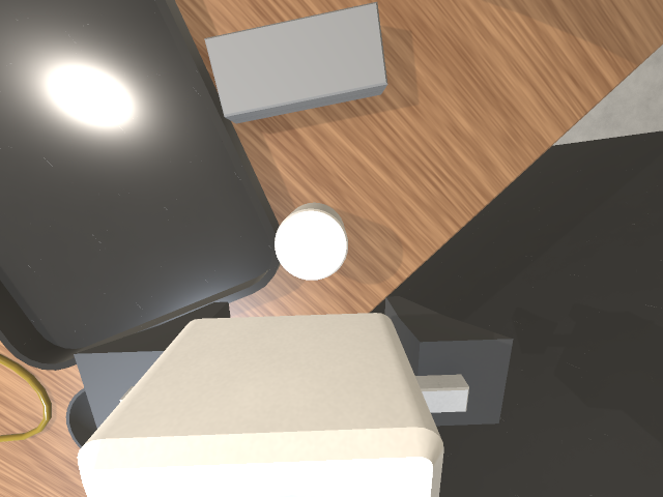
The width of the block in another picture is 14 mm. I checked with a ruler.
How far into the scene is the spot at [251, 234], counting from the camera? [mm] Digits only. 267
